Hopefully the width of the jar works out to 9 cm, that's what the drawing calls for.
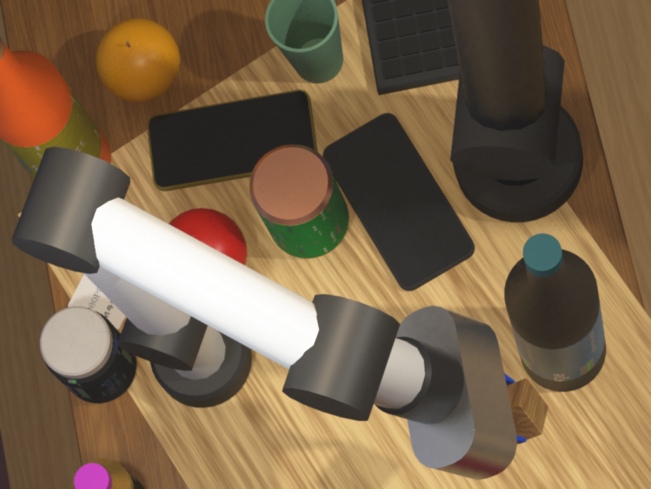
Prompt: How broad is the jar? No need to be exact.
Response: 7 cm

